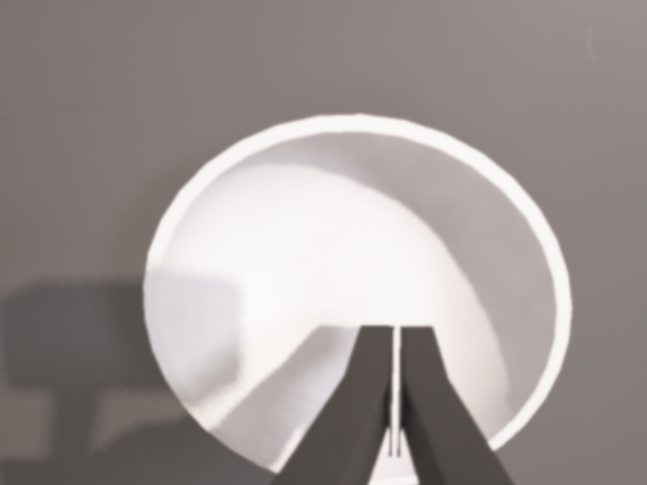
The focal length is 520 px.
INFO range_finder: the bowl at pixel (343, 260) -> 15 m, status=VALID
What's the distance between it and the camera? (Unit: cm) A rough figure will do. That 15 m doesn't fit this picture. I'd estimate 15 cm.
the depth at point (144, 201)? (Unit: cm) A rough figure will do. 15 cm.
